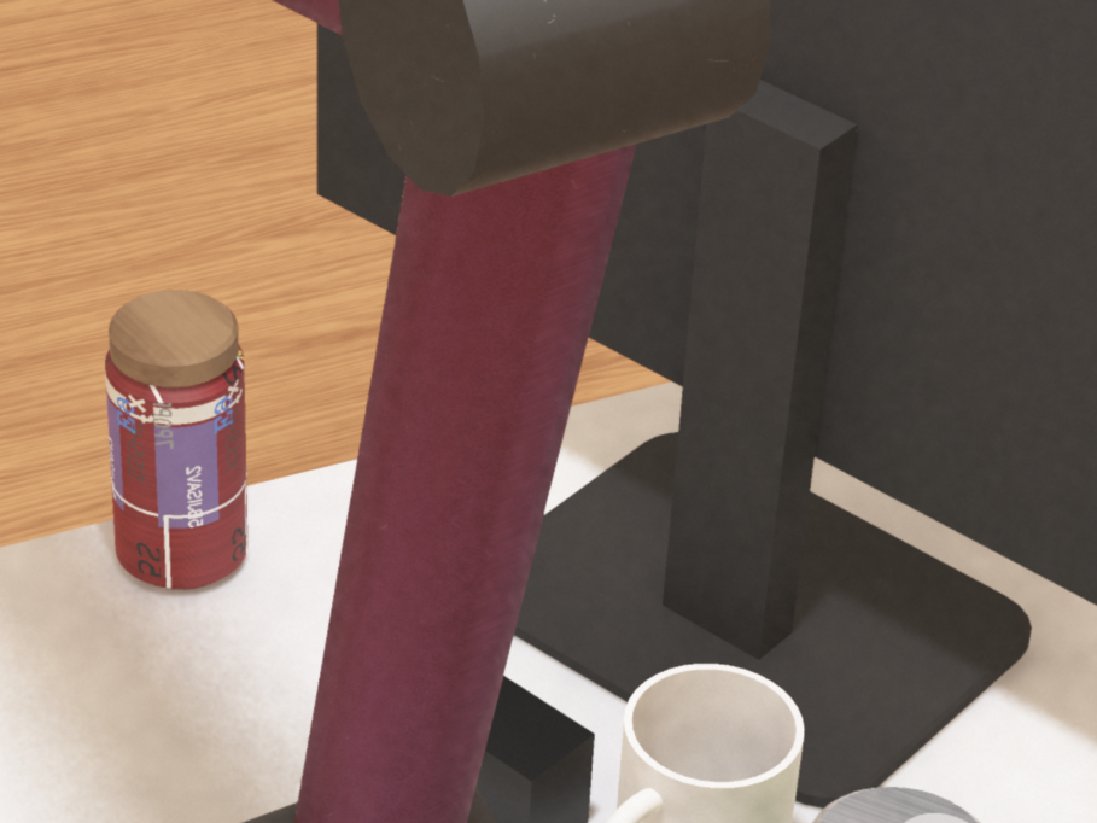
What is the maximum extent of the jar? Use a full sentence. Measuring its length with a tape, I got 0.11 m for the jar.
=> The longest visible dimension of the jar is 0.11 m.
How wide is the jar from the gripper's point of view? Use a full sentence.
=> The jar measures 0.05 m across.
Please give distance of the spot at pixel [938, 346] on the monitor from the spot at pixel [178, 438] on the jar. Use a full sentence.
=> As the crow flies, the spot at pixel [938, 346] on the monitor to the spot at pixel [178, 438] on the jar is 0.27 m.
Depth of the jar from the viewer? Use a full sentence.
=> The depth of the jar is 1.09 m.
